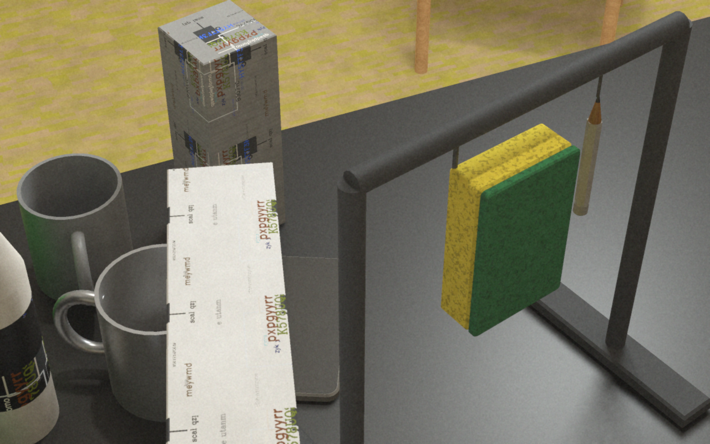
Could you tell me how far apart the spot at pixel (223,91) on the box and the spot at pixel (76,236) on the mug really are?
About 15cm.
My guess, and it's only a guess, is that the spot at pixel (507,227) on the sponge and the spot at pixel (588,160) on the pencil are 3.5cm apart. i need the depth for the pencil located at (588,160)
About 74.8cm.
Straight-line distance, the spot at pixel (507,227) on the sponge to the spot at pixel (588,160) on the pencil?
About 9.8cm.
